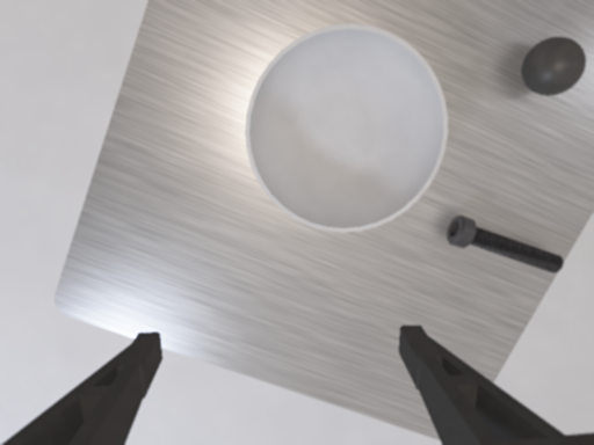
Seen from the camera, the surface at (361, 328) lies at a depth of 37.6 cm.
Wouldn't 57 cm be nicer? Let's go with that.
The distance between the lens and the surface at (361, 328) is 37.6 cm.
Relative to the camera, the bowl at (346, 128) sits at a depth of 33 cm.
